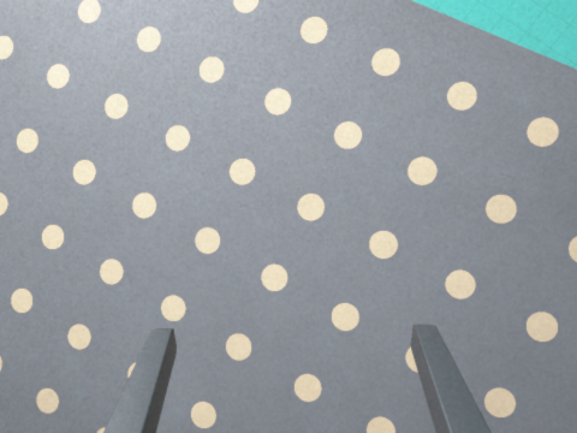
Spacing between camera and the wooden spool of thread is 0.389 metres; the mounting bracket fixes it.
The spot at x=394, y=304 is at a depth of 0.187 metres.
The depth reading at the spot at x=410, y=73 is 0.189 metres.
